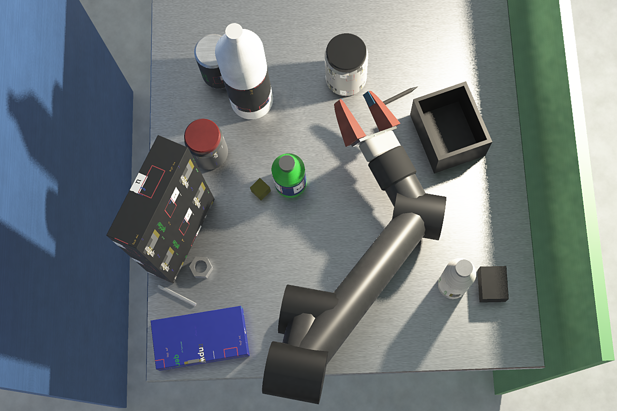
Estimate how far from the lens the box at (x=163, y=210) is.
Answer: 1.46 meters
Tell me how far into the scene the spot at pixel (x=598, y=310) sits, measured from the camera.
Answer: 1.44 meters
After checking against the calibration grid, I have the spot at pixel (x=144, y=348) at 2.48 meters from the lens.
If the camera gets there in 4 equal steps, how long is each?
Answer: 0.62 meters
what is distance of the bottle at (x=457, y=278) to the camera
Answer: 1.55 meters
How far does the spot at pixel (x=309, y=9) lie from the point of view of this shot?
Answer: 1.86 meters
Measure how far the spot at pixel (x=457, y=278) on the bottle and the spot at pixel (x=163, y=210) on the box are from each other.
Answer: 0.53 meters
